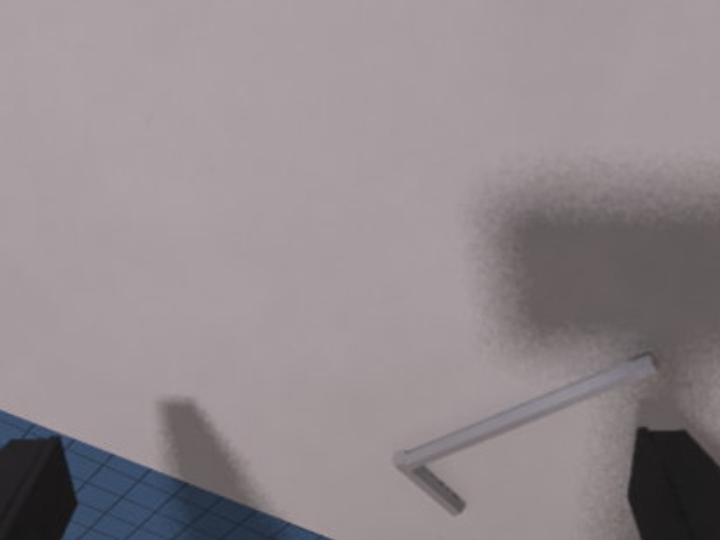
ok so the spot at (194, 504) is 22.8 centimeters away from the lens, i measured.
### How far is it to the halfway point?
11.4 centimeters

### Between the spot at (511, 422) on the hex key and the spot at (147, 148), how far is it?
about 9.7 centimeters

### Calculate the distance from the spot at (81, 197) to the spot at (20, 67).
about 2.7 centimeters

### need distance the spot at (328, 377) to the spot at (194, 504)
about 6.6 centimeters

